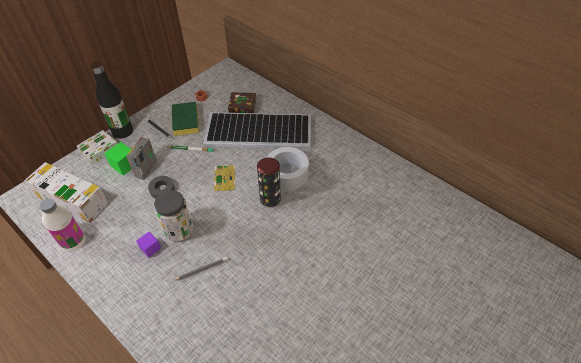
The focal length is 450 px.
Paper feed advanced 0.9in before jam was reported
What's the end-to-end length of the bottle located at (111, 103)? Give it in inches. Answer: 9.1in.
